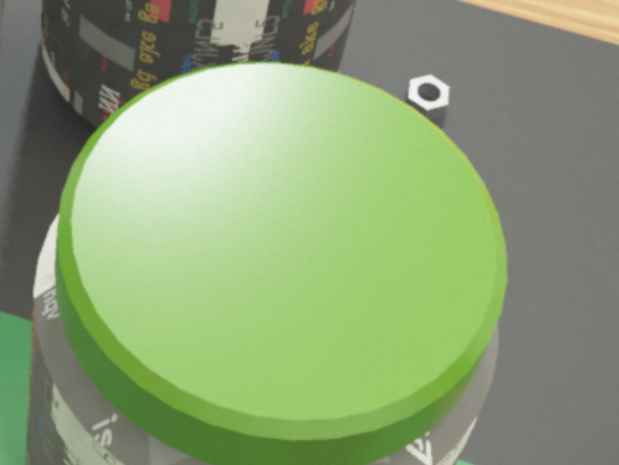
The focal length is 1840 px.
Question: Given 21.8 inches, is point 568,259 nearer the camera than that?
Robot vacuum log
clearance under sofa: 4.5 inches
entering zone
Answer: Yes.

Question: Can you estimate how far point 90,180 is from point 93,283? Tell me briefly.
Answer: The direct distance between point 93,283 and point 90,180 works out to 0.7 inches.

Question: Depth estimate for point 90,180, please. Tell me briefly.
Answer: Point 90,180 is at a depth of 10.6 inches.

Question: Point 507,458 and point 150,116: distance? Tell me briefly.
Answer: The distance from point 507,458 to point 150,116 is 6.3 inches.

